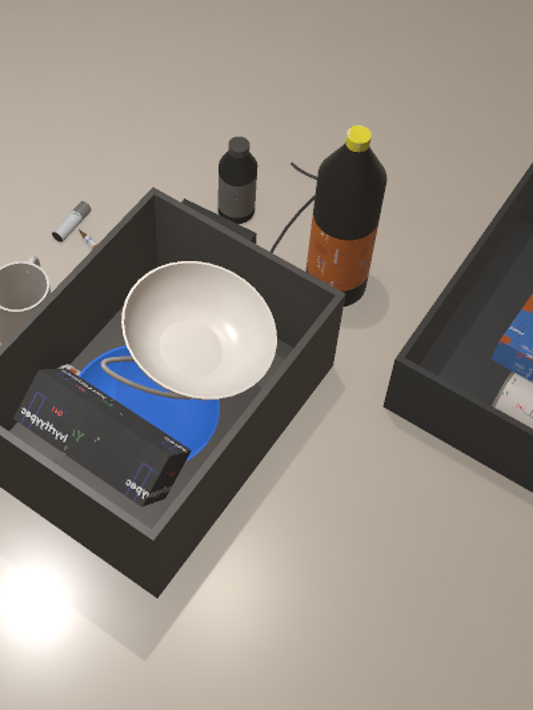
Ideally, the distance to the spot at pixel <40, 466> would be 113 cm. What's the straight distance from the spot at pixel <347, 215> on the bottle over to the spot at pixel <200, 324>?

23 cm

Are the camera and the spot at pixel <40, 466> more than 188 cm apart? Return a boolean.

False

